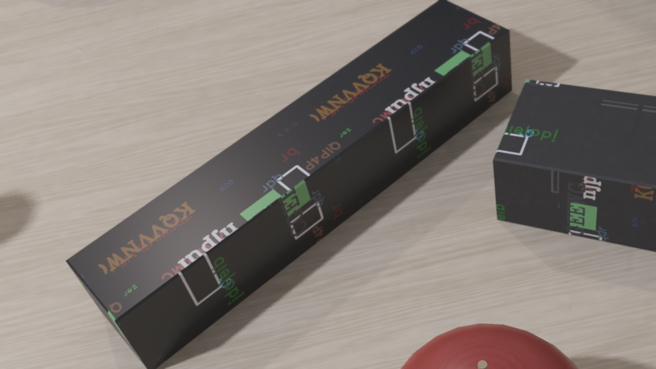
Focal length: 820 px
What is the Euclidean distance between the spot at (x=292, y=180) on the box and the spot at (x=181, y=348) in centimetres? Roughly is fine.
Around 8 cm.
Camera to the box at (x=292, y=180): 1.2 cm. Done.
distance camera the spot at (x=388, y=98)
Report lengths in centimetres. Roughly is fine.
Around 35 cm.
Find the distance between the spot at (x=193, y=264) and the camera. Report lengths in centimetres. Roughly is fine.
Around 31 cm.
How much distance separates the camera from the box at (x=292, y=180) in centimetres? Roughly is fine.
It looks closer to 33 cm, so I'd double-check that 1.2 cm.
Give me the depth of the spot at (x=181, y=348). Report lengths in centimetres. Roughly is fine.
Around 33 cm.
